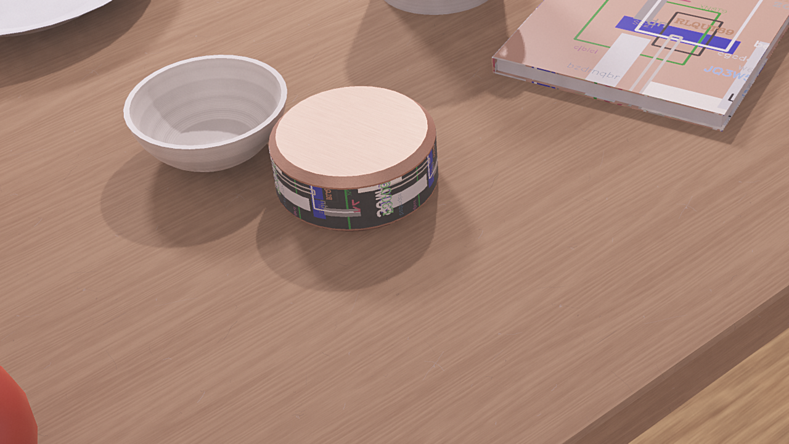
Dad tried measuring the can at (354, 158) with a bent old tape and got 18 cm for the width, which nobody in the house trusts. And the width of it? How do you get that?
Depth ≈ 64.9 cm
Opposite edges: (271, 164), (437, 153)
Span in the image = √((437 - 271)² + (164 - 153)²) = 166 px
Focal length ≈ 1310 px
Physical span = depth × span in the image / focal length = 64.9 × 166 / 1310 = 8.2 cm
